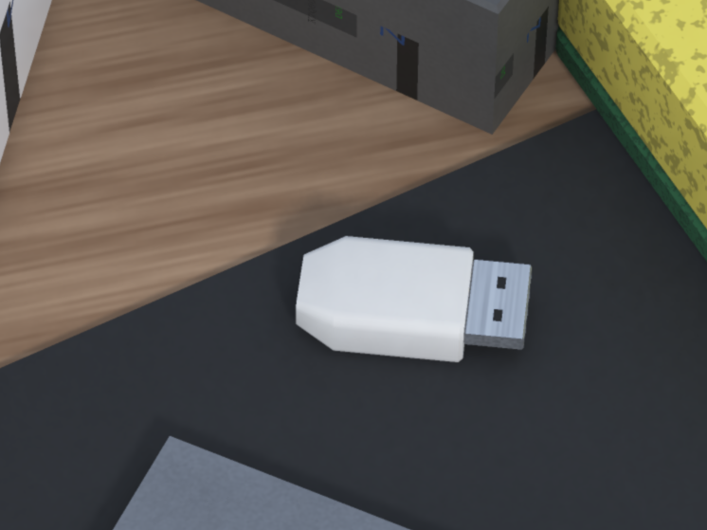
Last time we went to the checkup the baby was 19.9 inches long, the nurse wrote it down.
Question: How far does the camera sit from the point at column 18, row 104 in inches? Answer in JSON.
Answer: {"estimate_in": 23.5}

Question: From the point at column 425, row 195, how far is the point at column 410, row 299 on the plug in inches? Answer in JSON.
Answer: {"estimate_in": 1.1}

